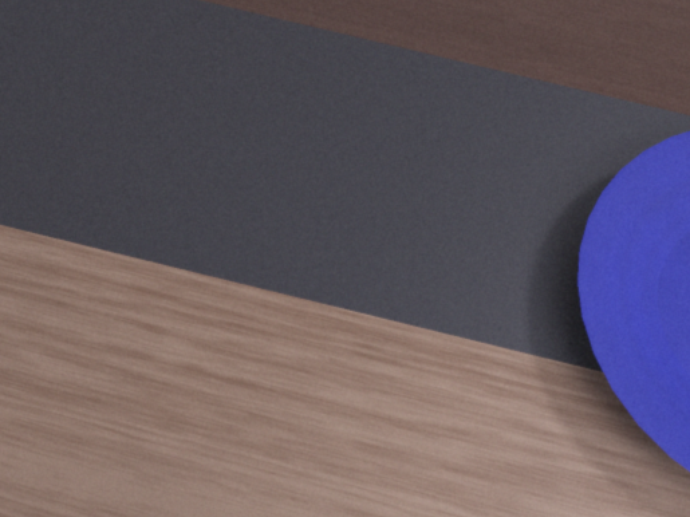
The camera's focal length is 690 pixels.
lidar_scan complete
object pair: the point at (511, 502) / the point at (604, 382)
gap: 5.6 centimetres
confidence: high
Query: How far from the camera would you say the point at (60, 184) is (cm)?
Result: about 29.2 centimetres
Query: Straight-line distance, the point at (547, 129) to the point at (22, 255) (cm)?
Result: about 22.2 centimetres
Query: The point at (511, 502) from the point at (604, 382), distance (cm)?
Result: 5.6 centimetres
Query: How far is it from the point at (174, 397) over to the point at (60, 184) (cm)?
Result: about 10.7 centimetres
